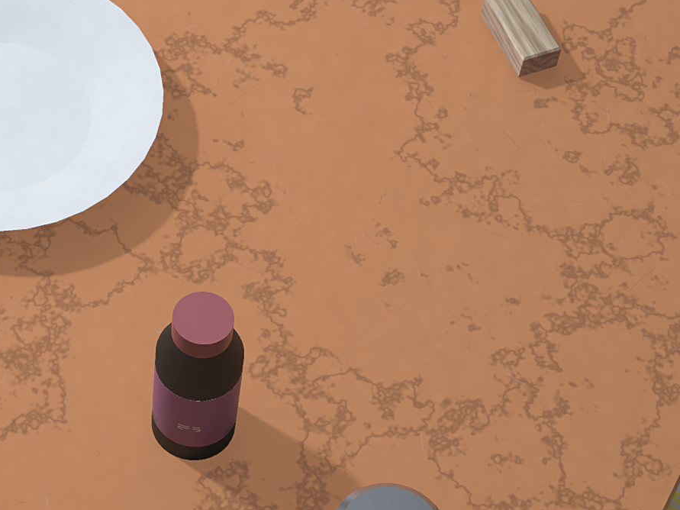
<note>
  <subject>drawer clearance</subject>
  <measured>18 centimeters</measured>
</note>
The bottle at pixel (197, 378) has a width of 4.3 centimeters.
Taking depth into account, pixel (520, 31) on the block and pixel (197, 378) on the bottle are 34.1 centimeters apart.
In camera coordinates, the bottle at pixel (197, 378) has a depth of 104.4 centimeters.
